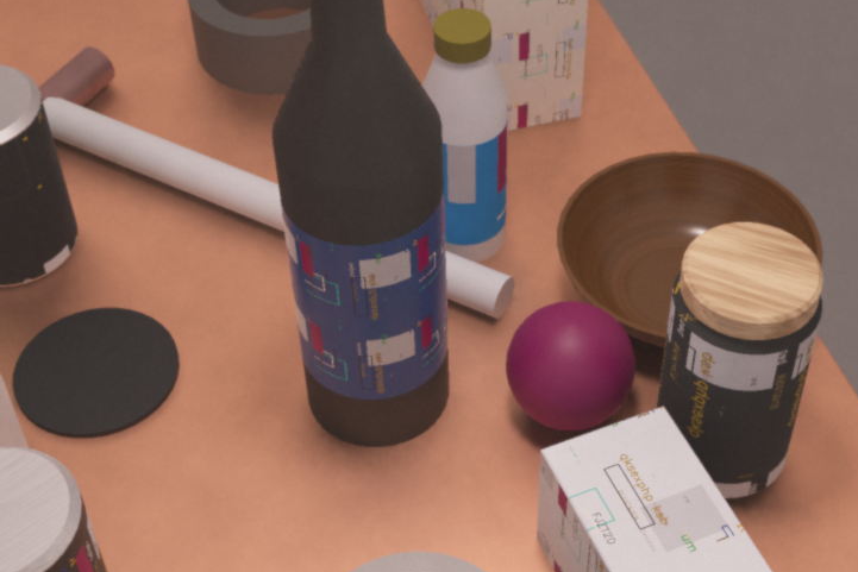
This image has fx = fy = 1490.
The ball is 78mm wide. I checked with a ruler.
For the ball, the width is 78mm.
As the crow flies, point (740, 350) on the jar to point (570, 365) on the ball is 122mm.
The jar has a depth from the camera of 797mm.
